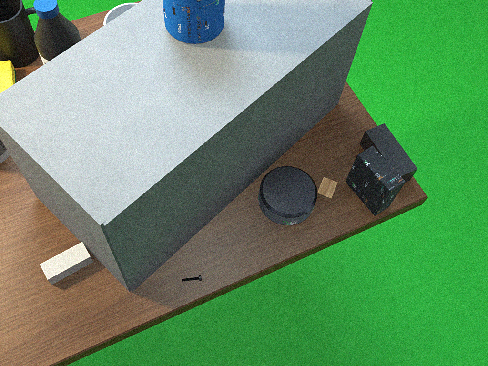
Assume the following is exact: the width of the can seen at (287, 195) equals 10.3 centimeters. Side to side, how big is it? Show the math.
Actual span = 10.3 cm (from the question)
So the width is 10.3 cm.
